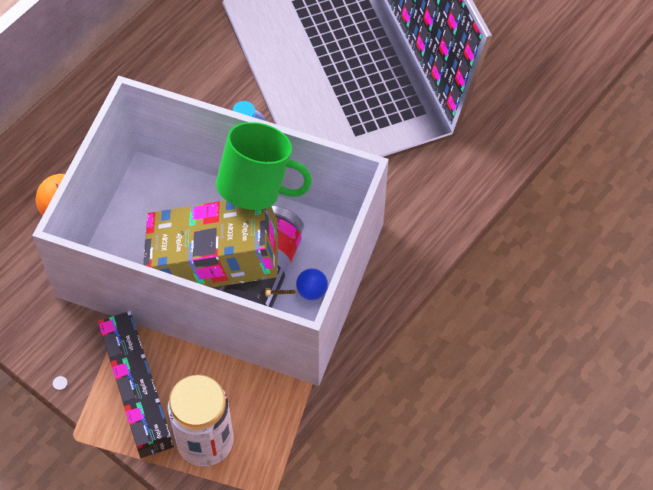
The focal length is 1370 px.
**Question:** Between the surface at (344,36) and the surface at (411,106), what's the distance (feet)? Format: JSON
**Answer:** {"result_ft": 0.5}

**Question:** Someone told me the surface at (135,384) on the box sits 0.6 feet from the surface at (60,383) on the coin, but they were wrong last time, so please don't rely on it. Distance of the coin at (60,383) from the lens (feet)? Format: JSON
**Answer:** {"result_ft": 5.9}

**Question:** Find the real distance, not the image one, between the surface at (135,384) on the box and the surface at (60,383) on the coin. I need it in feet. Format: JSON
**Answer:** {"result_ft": 0.4}

